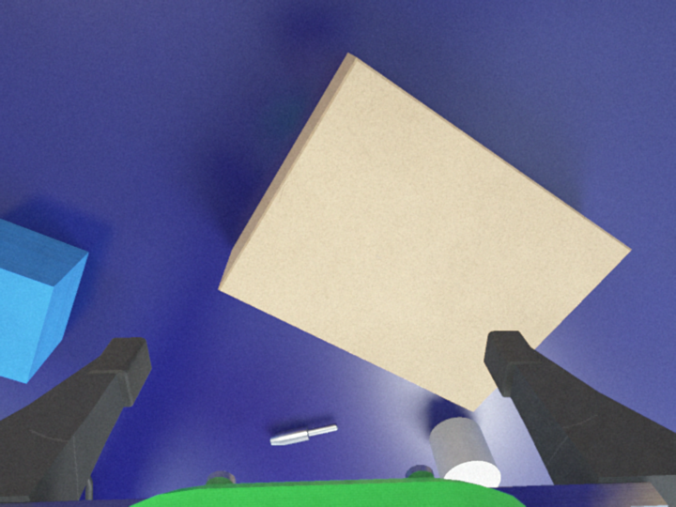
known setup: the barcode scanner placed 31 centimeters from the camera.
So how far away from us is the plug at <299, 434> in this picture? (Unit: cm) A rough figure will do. 27 centimeters.
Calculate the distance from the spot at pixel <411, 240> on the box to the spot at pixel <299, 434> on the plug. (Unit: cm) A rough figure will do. 15 centimeters.
